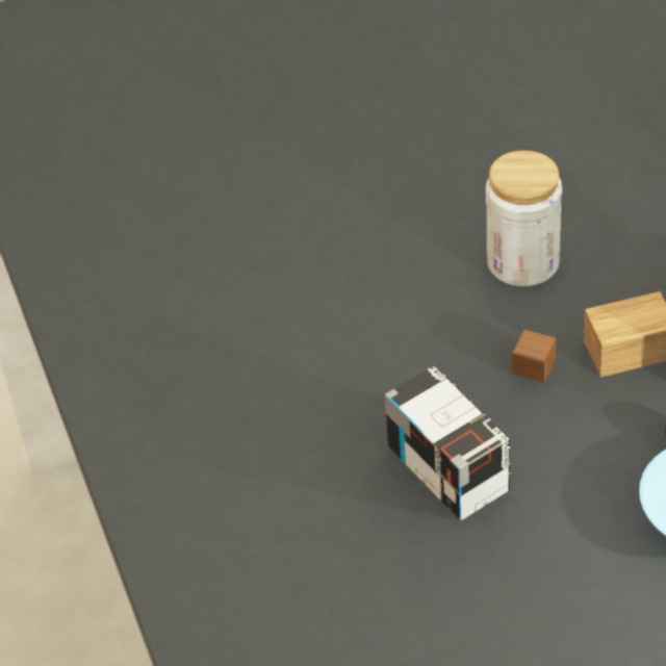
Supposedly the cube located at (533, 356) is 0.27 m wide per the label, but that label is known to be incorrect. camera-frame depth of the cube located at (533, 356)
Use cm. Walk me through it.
True size: about 4.5 cm
Edge pixels: (514, 350), (554, 361)
Apparent size = sqrt((554 - 514)^2 + (361 - 350)^2) = 41 px
Focal length: about 2050 px
Distance from the camera = focal length * true size / apparent size = 2050 * 4.5 / 41 = 225.0 cm
